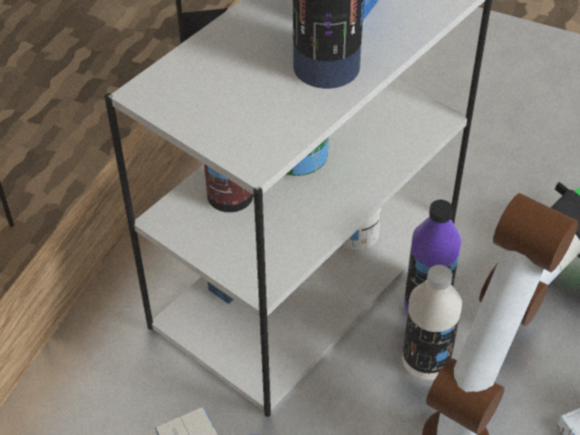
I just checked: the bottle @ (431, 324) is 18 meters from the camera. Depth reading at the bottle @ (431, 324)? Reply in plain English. 18 meters can't be right. It looks like about 1.36 meters.
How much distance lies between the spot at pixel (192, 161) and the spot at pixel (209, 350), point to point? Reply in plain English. Just about 0.38 meters.
